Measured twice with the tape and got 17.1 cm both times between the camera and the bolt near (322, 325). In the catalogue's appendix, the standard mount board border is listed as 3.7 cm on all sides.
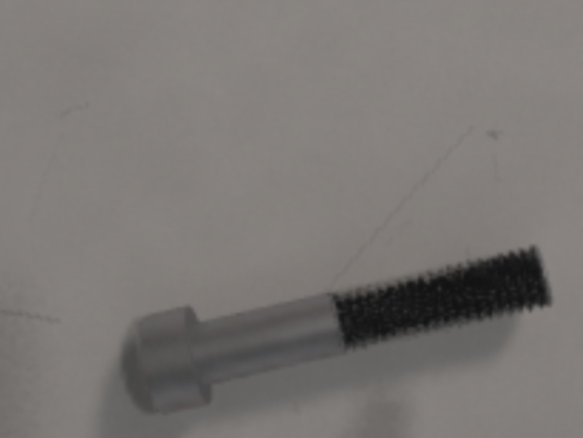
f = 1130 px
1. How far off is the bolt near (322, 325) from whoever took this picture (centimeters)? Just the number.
17.1
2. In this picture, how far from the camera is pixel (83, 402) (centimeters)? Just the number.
18.8
